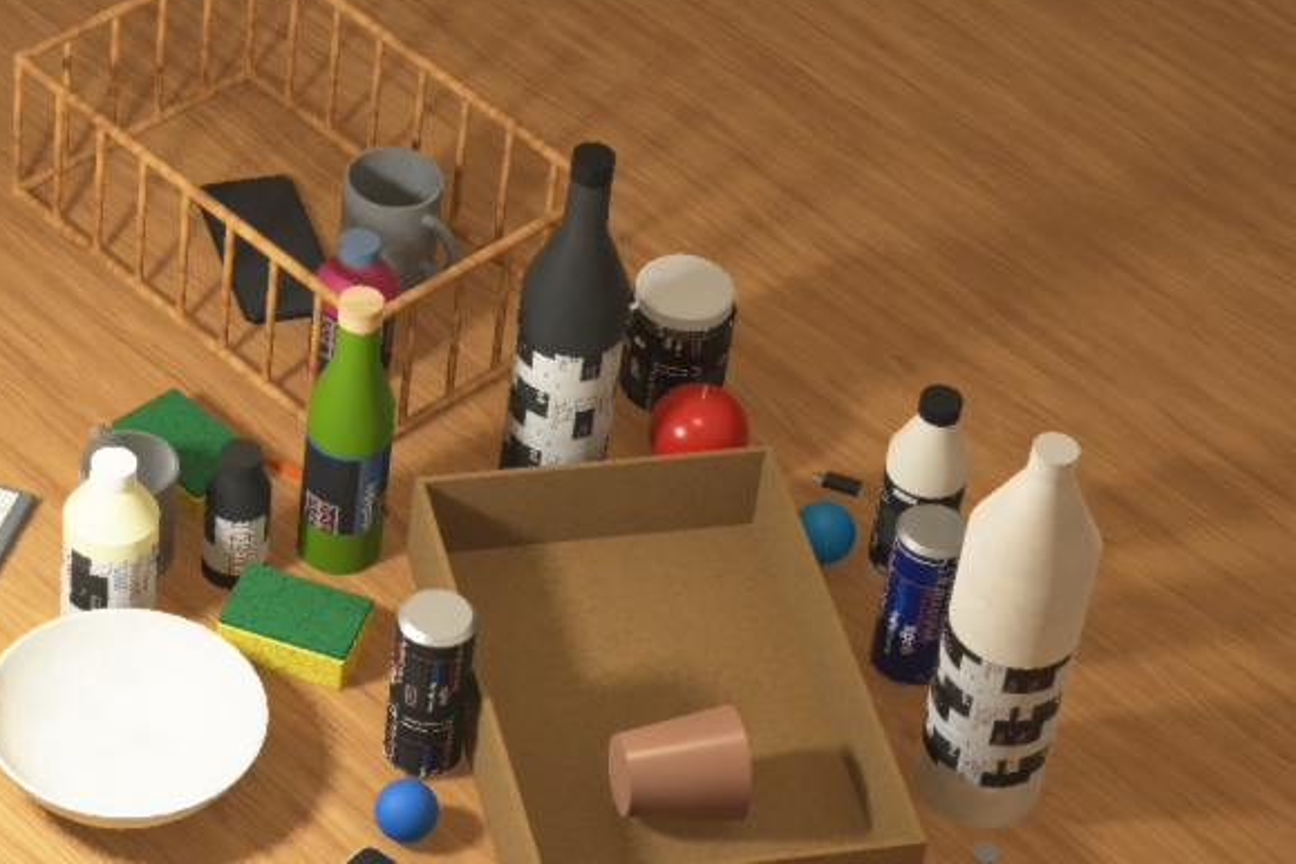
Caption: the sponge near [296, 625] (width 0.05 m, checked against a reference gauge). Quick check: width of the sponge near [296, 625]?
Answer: 0.05 m
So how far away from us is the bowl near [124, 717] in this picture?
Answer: 2.24 m
